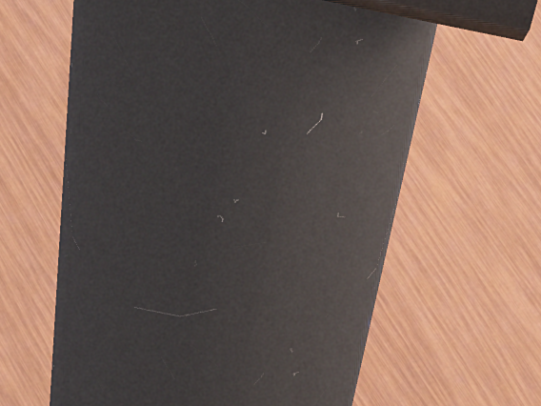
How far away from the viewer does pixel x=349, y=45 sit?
26.8 inches

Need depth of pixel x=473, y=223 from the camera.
57.6 inches

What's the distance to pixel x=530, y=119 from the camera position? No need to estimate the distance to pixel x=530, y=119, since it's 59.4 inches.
59.4 inches

